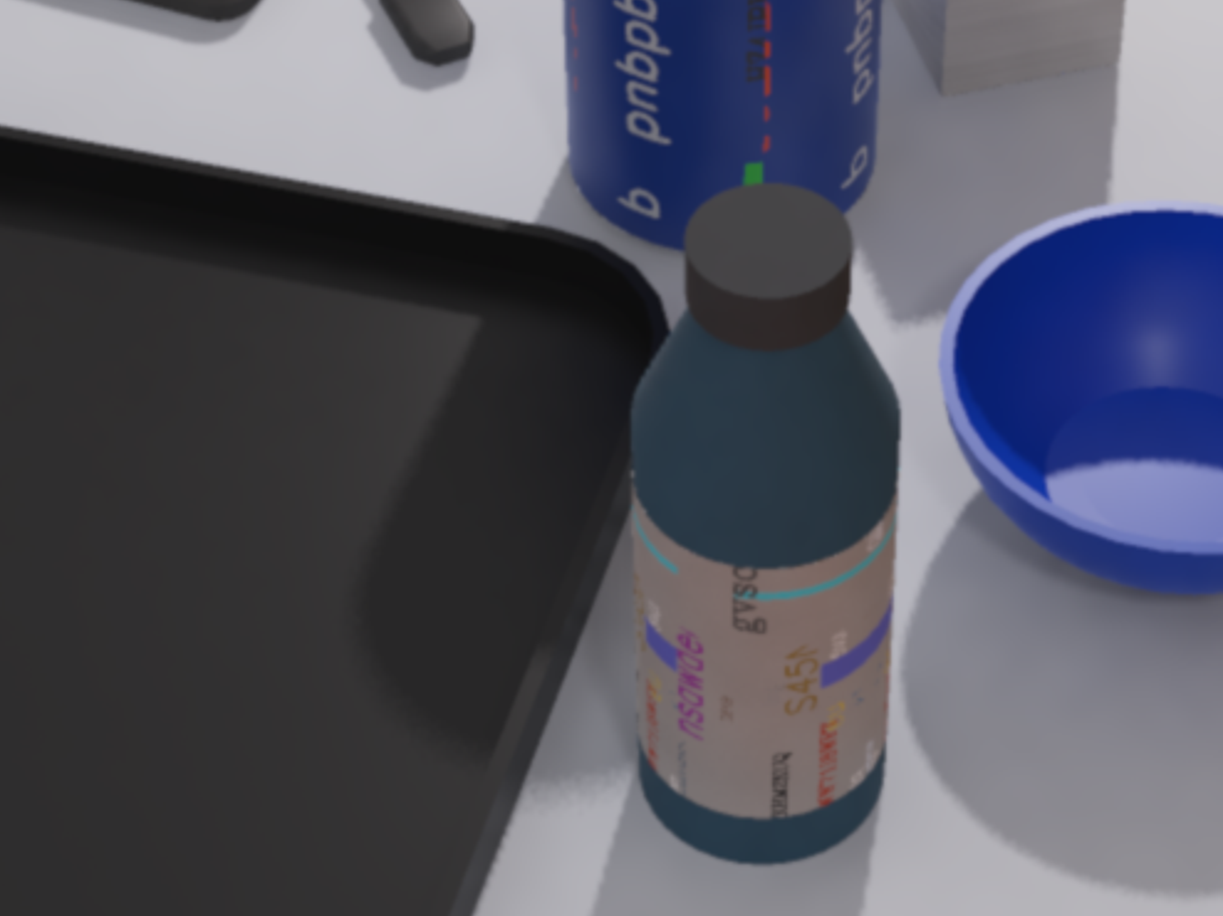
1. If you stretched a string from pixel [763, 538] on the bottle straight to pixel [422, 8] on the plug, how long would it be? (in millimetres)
283
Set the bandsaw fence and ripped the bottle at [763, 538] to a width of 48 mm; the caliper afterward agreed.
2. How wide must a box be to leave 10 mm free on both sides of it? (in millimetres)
68
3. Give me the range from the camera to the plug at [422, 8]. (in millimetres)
913
